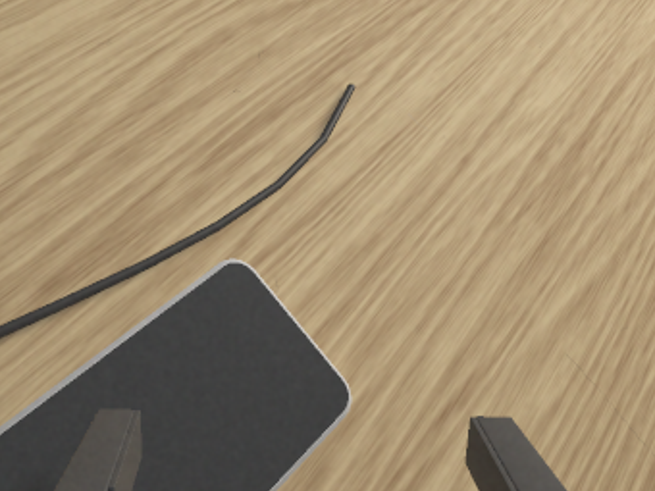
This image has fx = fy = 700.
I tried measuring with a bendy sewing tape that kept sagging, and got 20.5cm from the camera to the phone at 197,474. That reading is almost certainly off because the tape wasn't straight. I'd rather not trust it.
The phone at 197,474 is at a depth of 21.1cm.
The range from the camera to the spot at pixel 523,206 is 34.5cm.
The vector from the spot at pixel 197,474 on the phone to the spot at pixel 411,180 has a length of 16.4cm.
